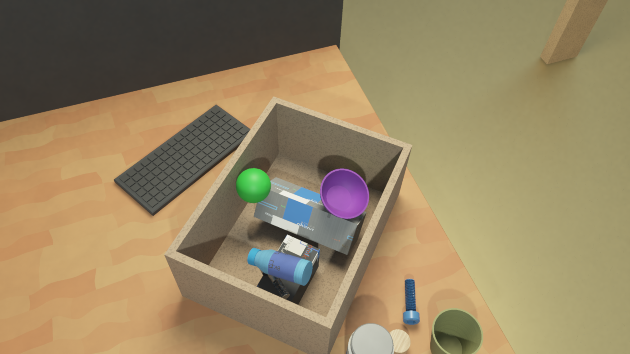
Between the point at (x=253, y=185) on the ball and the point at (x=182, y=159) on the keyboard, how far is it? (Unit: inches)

10.9 inches.

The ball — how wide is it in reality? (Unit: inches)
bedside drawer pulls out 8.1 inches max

2.5 inches.

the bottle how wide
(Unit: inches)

1.6 inches.

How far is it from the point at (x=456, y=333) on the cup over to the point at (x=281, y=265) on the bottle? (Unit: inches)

13.9 inches.

